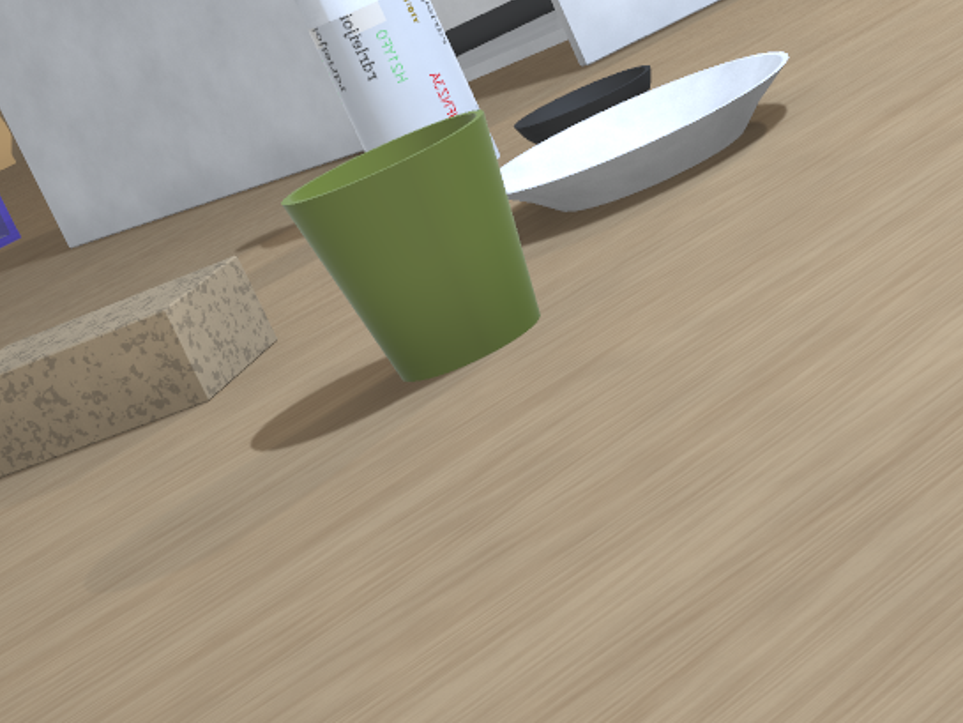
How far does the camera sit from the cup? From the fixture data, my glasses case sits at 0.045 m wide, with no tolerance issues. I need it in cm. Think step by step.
True size ≈ 6.5 cm
Opposite edges: (344, 294), (512, 210)
Size in the image = sqrt((512 - 344)^2 + (294 - 210)^2) = 188 px
Focal length ≈ 2060 px
Depth = focal length * true size / size in the image = 2060 * 6.5 / 188 = 71.2 cm
